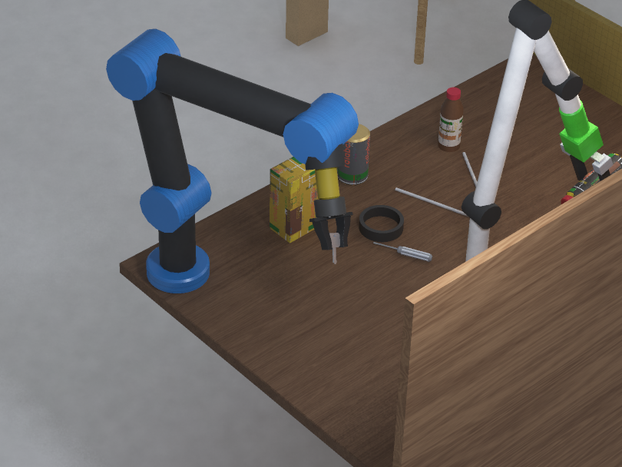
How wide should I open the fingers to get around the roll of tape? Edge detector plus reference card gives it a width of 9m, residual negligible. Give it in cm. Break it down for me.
9m can't be right, so I'll go by the picture.
Distance from the camera: about 372.4 cm
Opposite edges: (359, 223), (403, 223)
Span in the image = 403 - 359 = 44 px
Focal length: about 1810 px
Real span = distance from the camera * span in the image / focal length = 372.4 * 44 / 1810 = 9.1 cm
